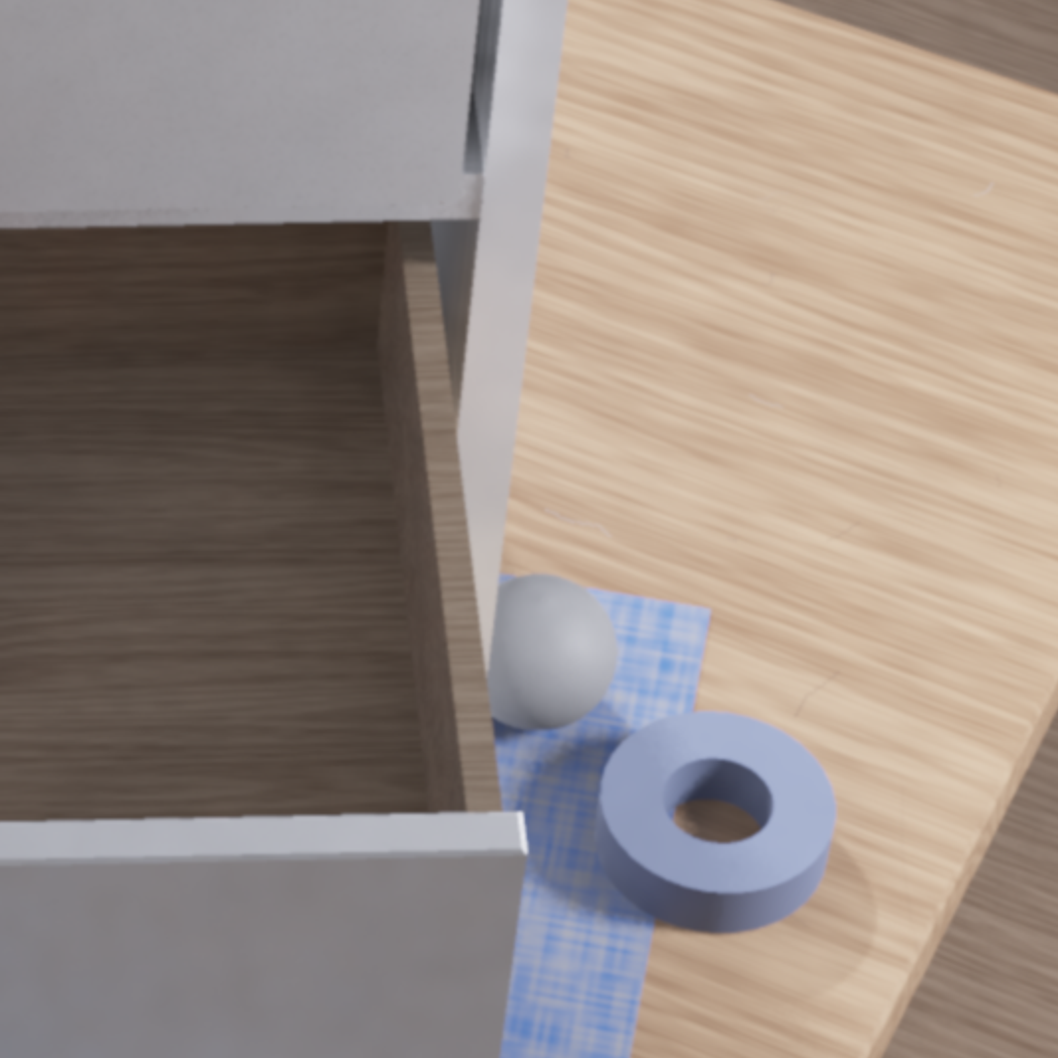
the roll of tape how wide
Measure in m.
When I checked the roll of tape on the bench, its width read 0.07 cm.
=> It looks closer to 0.07 m, so I'd double-check that 0.07 cm.
